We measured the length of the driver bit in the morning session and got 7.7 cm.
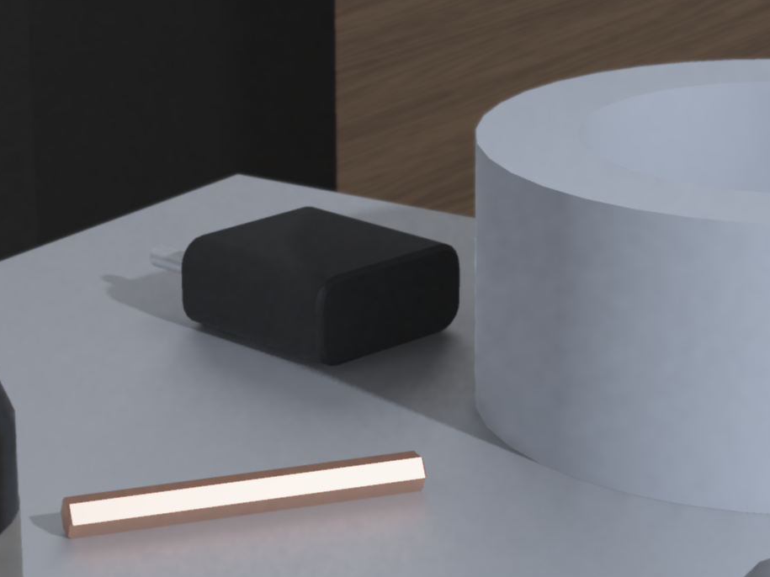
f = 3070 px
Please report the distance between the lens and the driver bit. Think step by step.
Real span ~ 7.7 cm (given)
Endpoints: (61, 518), (424, 470)
Apparent span = sqrt((424 - 61)**2 + (518 - 470)**2) = 366 px
Distance = focal length * real span / apparent span = 3070 * 7.7 / 366 = 64.6 cm
